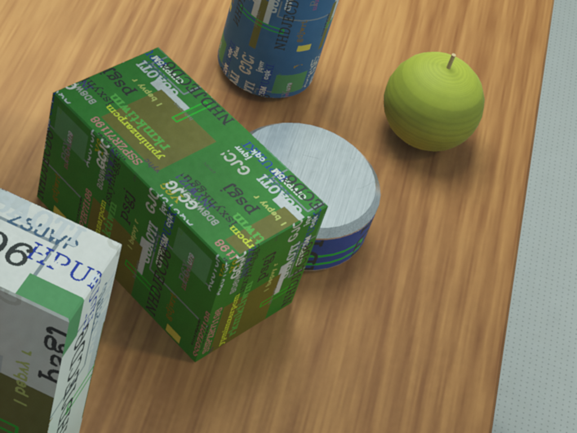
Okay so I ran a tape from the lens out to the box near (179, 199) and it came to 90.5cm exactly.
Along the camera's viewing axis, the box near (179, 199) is 90.5cm out.
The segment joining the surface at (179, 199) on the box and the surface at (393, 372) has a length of 20.6cm.
